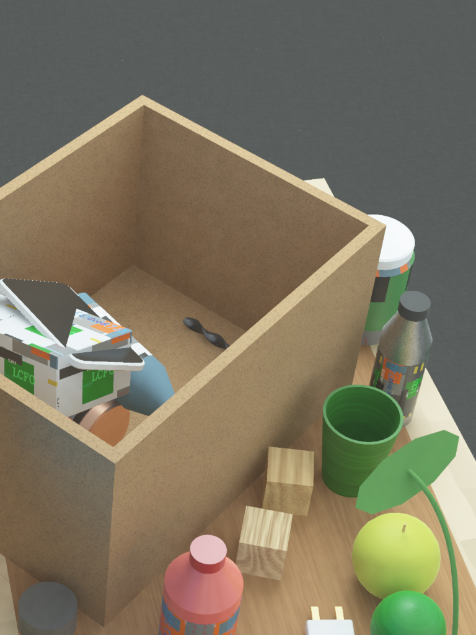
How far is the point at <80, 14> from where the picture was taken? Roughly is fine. 3.52 m
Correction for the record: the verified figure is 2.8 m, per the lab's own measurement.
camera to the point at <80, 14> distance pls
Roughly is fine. 2.8 m
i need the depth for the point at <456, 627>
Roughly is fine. 0.85 m
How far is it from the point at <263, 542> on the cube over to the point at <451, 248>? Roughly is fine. 1.39 m
